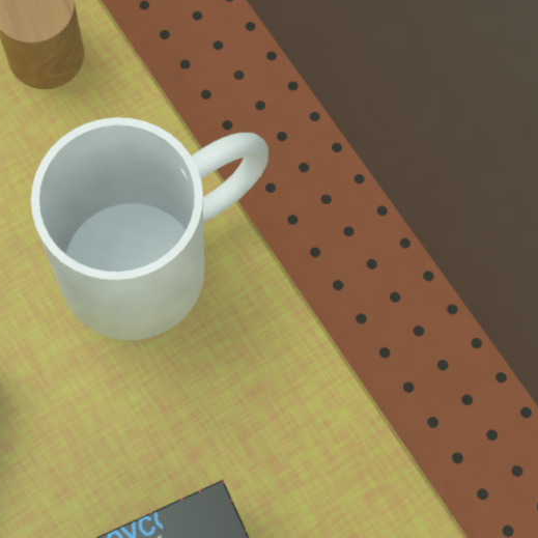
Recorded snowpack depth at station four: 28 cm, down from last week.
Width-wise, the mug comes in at 7.3 cm.
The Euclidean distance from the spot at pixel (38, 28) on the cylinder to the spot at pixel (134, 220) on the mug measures 9.4 cm.
